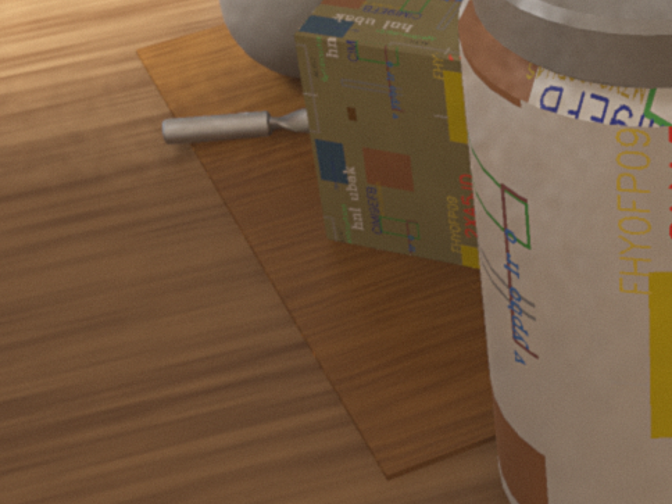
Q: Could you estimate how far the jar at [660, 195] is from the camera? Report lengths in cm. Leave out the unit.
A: 34.1
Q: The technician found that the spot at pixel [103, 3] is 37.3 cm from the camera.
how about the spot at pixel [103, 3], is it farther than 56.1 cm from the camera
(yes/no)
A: No.
